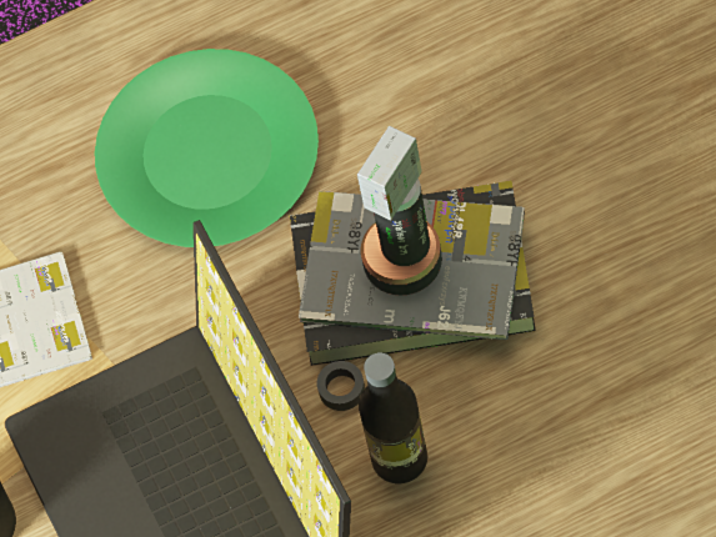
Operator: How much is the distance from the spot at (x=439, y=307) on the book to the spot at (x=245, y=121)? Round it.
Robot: 1 ft
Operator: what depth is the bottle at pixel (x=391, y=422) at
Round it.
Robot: 11 ft
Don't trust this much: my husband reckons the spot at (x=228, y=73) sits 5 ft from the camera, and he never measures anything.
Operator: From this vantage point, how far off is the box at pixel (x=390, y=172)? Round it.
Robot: 11 ft
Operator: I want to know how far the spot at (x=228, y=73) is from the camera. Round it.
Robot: 12 ft
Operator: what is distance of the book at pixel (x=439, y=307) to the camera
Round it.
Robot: 11 ft
